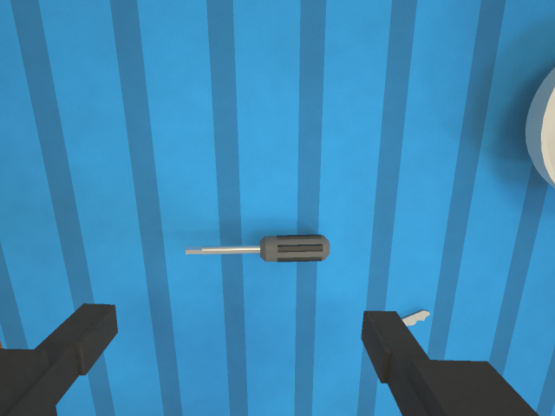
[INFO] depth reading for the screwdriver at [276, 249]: 181 mm
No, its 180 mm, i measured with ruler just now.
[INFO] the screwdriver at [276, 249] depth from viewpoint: 180 mm
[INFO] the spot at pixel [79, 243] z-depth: 184 mm
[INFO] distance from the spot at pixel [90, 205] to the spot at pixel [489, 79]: 237 mm
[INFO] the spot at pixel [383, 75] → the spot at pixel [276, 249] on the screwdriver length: 113 mm
